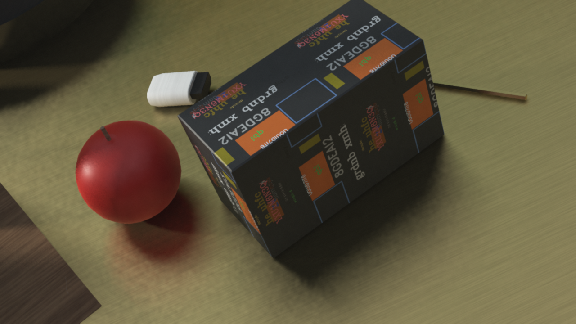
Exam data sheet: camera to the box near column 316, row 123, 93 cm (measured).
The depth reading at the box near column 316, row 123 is 93 cm.
